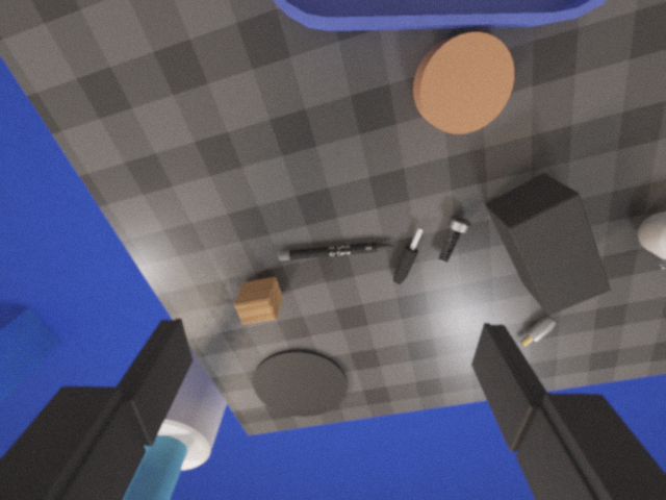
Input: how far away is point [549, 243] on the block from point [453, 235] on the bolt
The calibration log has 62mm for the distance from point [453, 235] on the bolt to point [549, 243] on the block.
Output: 62mm
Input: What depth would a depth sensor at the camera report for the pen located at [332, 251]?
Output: 269mm
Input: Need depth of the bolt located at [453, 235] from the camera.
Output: 255mm
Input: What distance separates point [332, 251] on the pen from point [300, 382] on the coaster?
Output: 163mm
